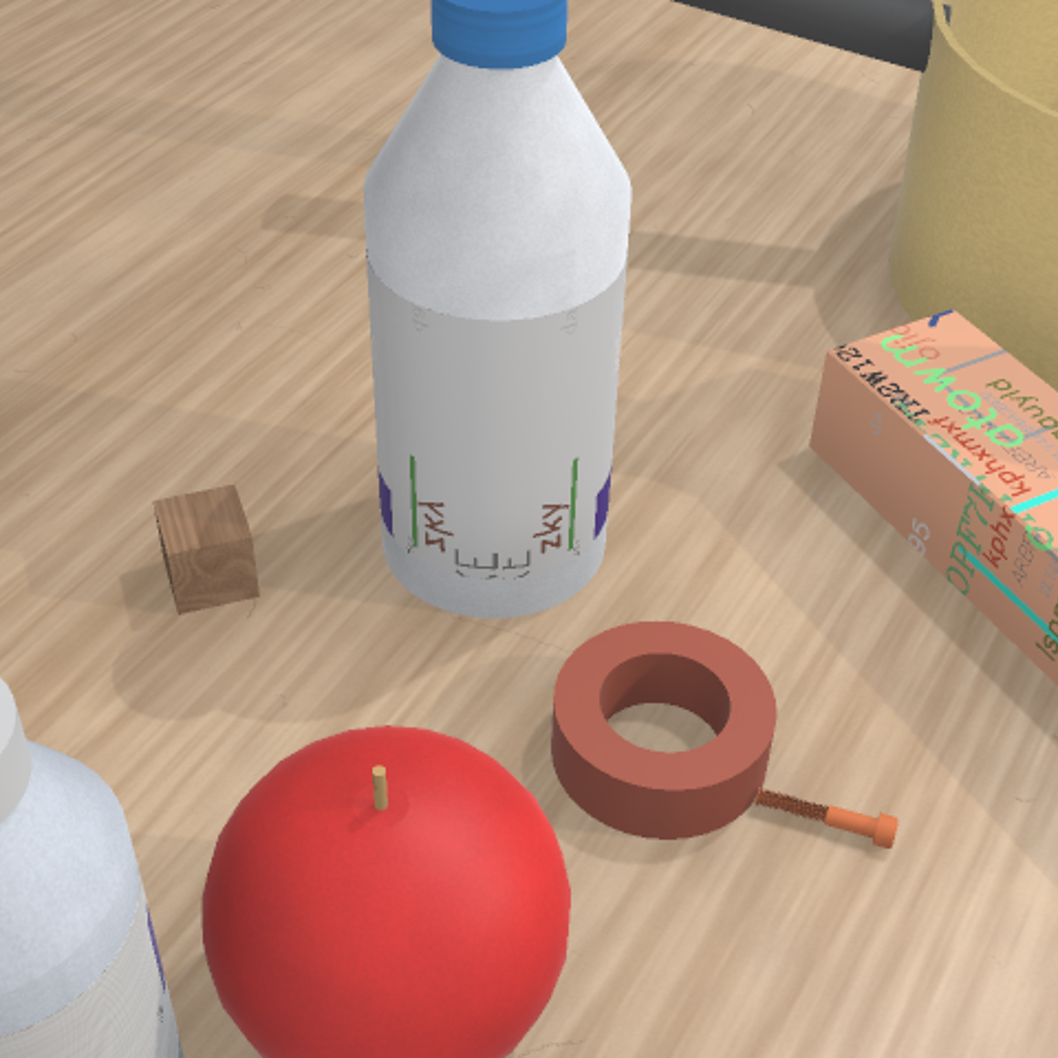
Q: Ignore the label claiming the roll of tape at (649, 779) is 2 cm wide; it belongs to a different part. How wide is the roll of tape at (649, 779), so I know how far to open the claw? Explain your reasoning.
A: Distance ~ 38.3 cm
Endpoints: (552, 730), (772, 730)
Apparent size = 772 - 552 = 220 px
Focal length ~ 1600 px
True size = distance * apparent size / focal length = 38.3 * 220 / 1600 = 5.3 cm
